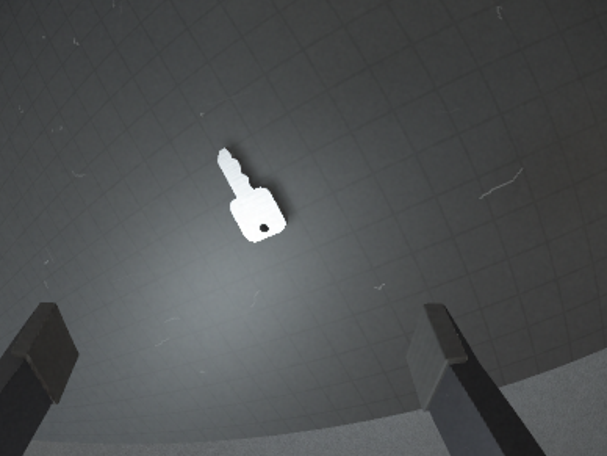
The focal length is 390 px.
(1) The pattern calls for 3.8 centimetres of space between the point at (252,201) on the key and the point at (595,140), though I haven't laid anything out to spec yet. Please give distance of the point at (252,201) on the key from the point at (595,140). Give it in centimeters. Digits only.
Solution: 12.7
